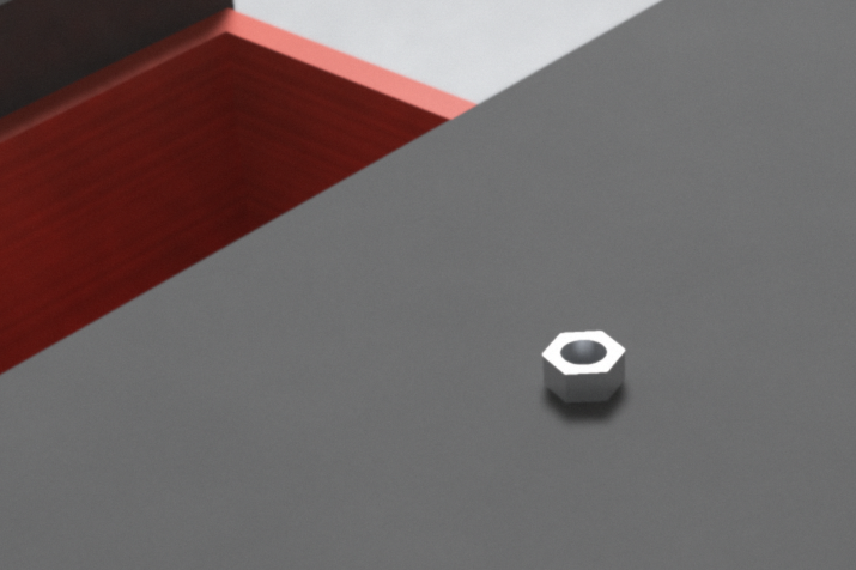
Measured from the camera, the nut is 331 mm away.
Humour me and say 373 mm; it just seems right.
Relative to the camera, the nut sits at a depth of 331 mm.
